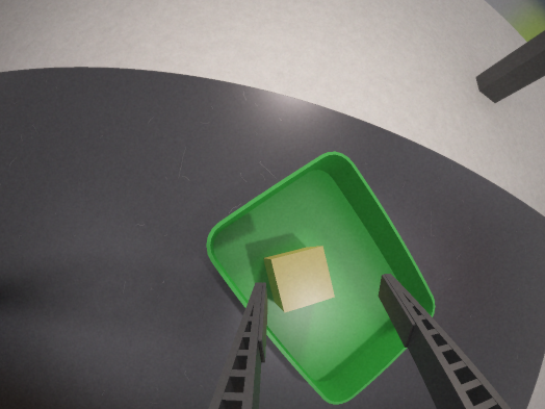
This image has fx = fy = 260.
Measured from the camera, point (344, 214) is 30 cm away.
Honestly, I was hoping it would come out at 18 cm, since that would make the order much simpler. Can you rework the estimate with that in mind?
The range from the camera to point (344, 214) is 30 cm.
